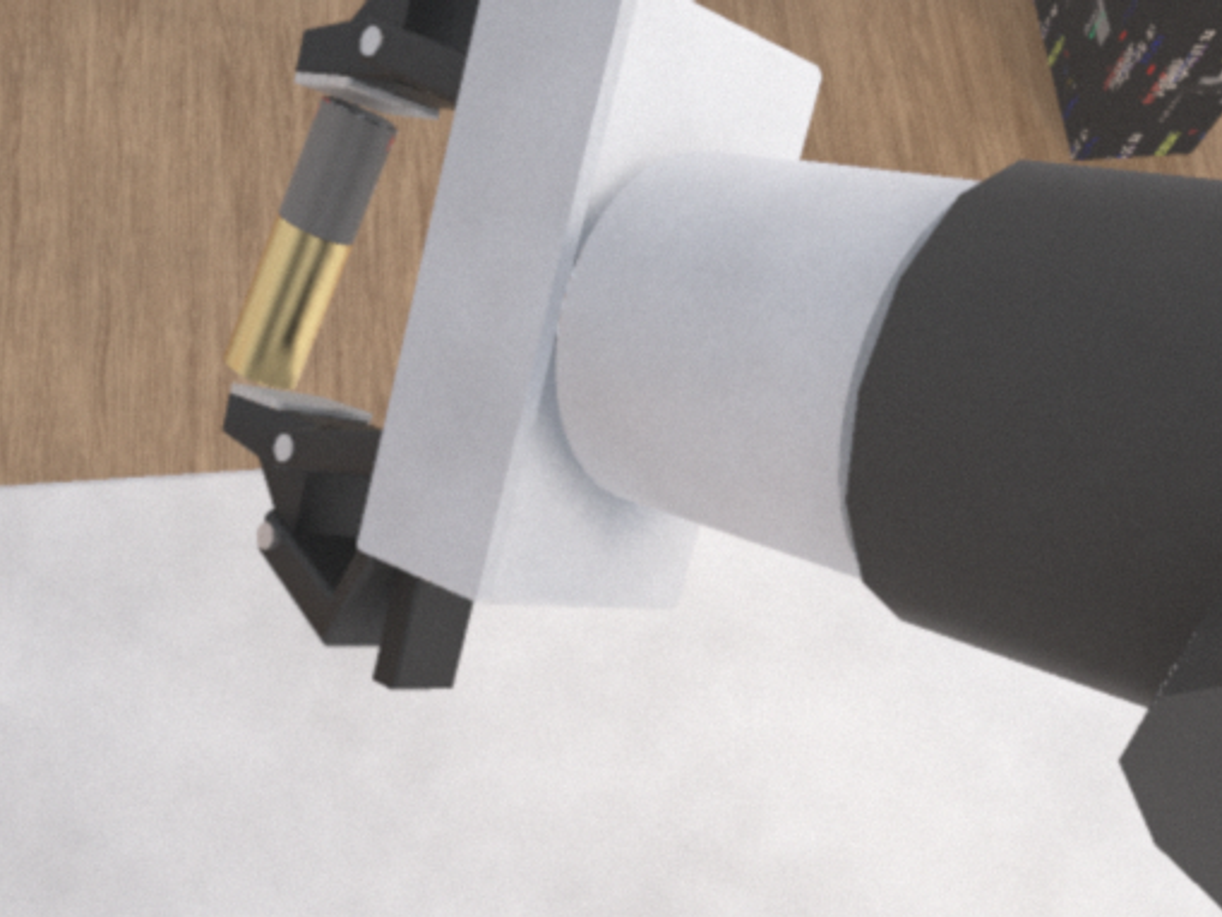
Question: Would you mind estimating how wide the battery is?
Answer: Something like 0.5 inches.

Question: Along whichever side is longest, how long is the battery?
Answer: About 2 inches.

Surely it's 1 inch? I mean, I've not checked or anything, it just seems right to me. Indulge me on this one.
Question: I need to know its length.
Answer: About 2 inches.

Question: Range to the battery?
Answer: Depth: 10 inches.

